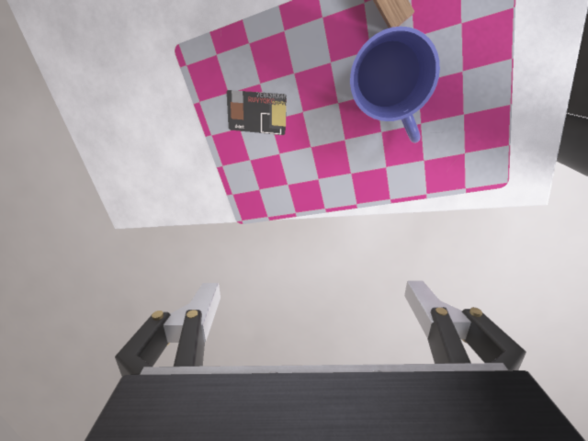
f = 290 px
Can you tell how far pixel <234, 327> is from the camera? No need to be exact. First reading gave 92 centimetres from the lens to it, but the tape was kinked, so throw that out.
186 centimetres.
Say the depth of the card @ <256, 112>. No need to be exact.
41 centimetres.
